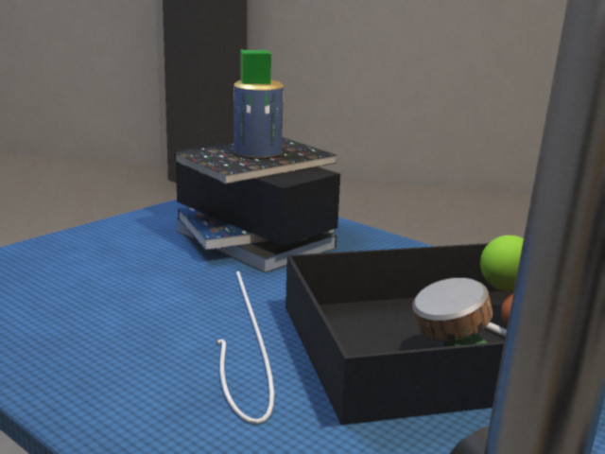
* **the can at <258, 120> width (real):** 7.1cm
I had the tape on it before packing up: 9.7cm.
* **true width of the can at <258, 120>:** 9.7cm
